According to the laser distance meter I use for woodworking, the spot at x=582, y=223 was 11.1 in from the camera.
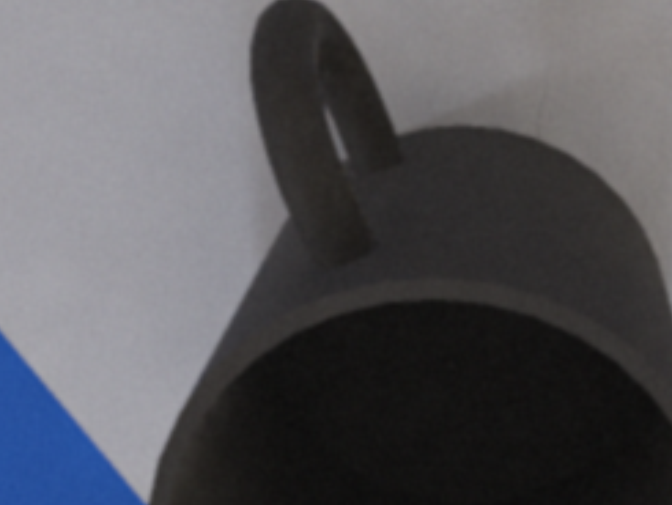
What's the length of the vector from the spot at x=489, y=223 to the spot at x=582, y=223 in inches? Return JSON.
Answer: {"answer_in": 1.2}
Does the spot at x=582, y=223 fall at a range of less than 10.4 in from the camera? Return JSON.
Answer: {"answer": false}
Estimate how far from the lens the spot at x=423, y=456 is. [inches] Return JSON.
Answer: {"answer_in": 14.1}
